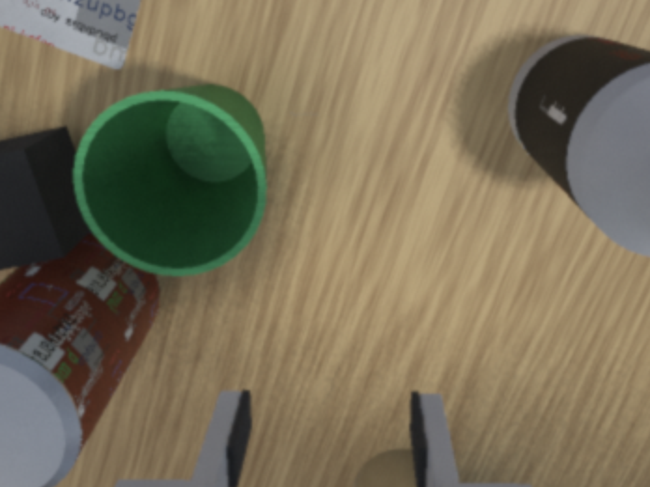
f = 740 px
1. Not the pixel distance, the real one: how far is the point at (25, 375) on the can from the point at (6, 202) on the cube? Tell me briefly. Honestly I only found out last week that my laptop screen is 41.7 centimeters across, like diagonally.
9 centimeters
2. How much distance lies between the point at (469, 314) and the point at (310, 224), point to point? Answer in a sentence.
I get 9.3 centimeters.
